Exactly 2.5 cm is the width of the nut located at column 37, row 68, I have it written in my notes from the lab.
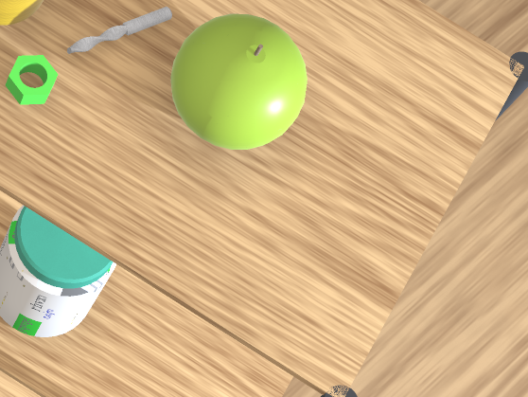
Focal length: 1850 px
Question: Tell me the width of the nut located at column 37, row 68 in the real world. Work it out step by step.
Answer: Actual span ≈ 2.5 cm (as stated)
There's nothing to calculate: the width is 2.5 cm.
